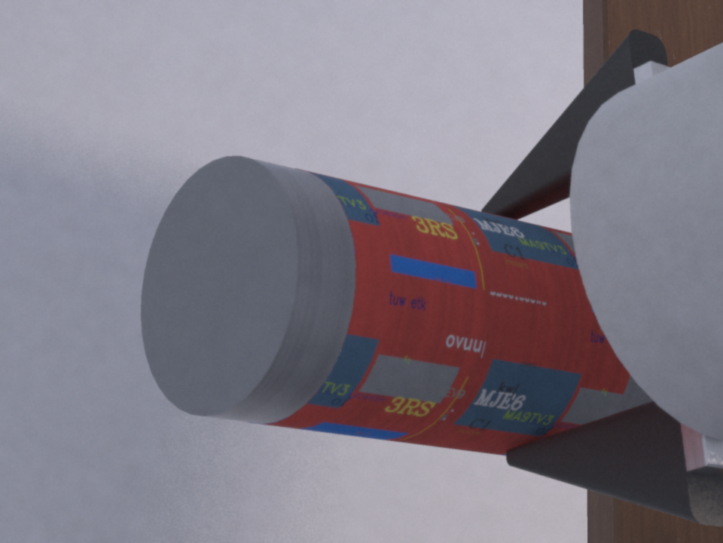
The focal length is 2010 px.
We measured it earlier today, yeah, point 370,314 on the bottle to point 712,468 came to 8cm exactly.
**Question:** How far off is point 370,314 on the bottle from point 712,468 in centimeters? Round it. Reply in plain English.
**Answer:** I'll go with the given 8cm.

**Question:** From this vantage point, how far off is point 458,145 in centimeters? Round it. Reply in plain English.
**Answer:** 207cm from the camera.

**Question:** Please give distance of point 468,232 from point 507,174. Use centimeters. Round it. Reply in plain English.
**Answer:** 161cm

